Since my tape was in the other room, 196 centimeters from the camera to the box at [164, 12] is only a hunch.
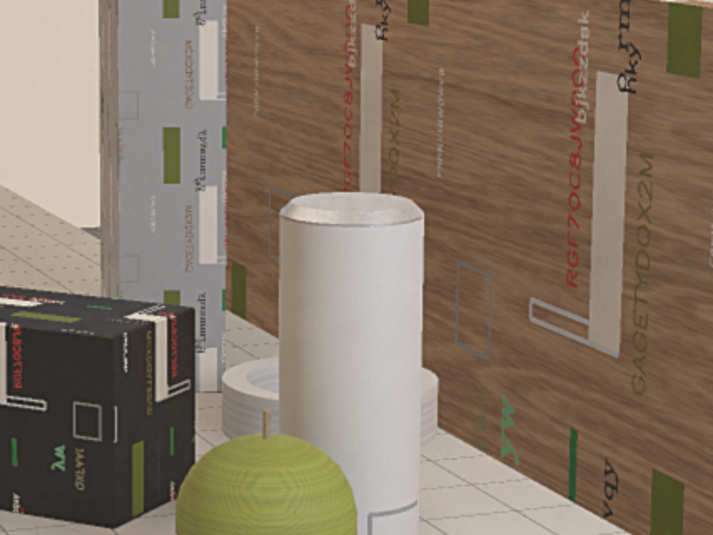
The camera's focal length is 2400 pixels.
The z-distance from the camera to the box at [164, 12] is 112.1 centimeters.
